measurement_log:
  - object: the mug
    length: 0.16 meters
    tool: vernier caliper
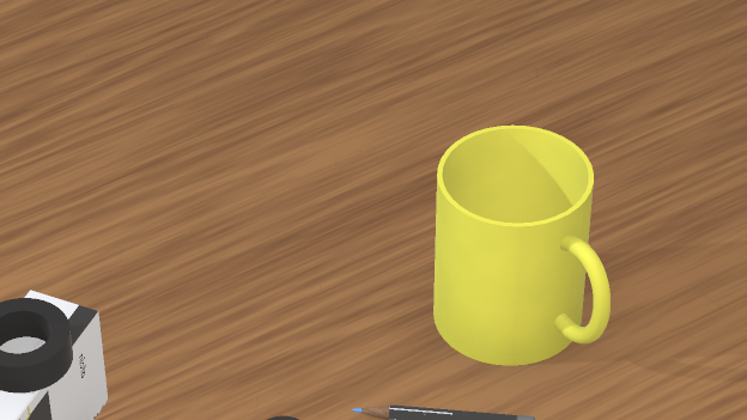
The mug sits 1.62 meters from the camera.
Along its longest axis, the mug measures 0.16 meters.
